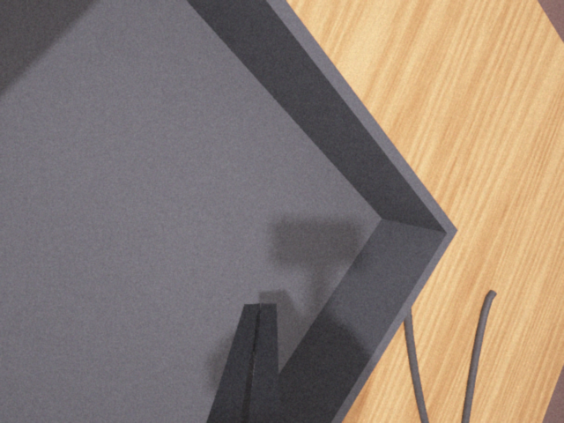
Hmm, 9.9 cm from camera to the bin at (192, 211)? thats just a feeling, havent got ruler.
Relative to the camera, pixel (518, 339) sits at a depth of 37.6 cm.
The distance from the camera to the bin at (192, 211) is 18.6 cm.
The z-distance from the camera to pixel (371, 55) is 23.1 cm.
